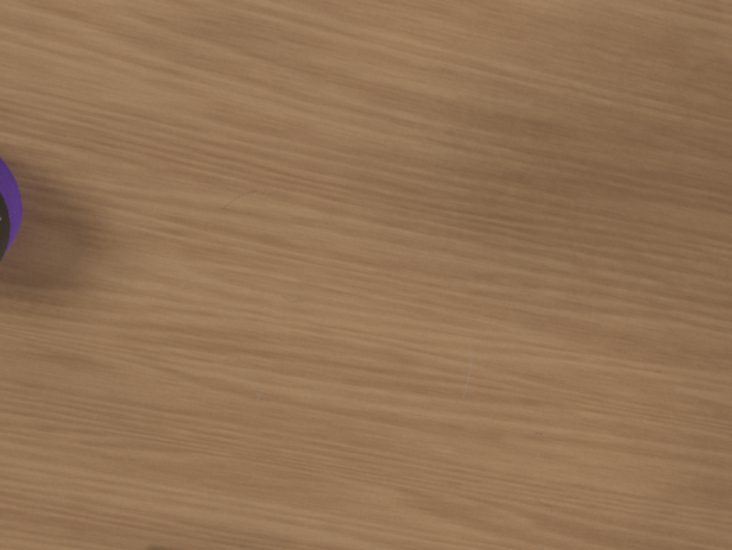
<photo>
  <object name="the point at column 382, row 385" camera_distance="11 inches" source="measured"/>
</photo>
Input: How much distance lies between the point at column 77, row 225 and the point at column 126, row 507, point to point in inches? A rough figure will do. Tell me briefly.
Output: I get 4 inches.
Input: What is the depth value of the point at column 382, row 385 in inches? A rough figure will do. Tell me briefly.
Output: That's 11 inches.
